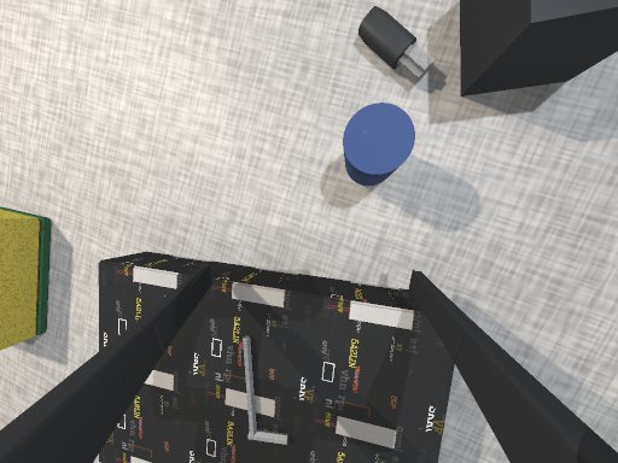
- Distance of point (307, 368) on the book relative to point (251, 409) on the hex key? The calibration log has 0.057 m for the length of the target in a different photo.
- Looks like 0.04 m.
